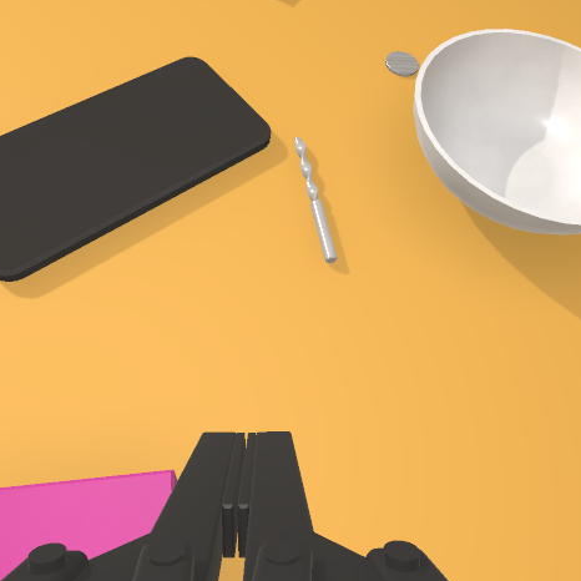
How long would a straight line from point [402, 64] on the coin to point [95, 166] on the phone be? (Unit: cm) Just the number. 20
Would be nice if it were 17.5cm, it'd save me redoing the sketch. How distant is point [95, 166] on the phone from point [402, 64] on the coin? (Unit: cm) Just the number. 20
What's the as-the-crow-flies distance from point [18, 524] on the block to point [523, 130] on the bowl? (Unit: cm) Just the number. 31.8
